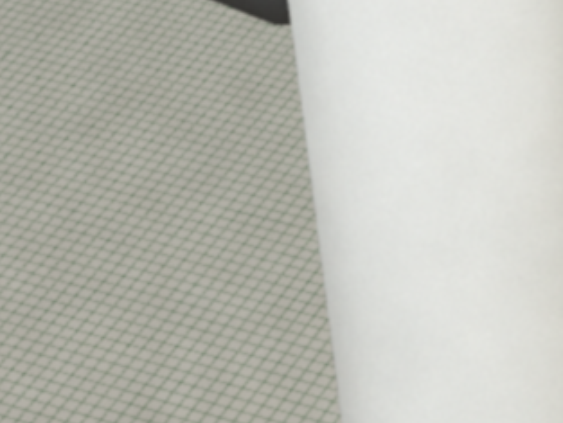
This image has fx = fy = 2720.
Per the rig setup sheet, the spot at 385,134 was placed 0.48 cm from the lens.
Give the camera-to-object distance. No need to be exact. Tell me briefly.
About 0.48 meters, going by the photo. Is 0.48 cm a typo?
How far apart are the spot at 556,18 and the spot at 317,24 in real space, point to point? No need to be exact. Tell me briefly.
approx 0.04 meters
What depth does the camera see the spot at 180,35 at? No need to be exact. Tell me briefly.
About 2.95 meters from the camera.
